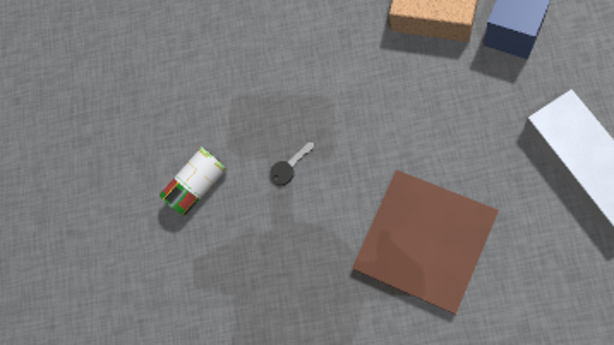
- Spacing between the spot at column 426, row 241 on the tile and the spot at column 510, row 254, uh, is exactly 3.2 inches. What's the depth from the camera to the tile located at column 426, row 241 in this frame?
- 22.2 inches from the camera.
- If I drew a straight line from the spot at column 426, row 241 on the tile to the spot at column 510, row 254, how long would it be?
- Straight line: 3.2 inches.
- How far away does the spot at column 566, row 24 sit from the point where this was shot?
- 23.9 inches from the camera.
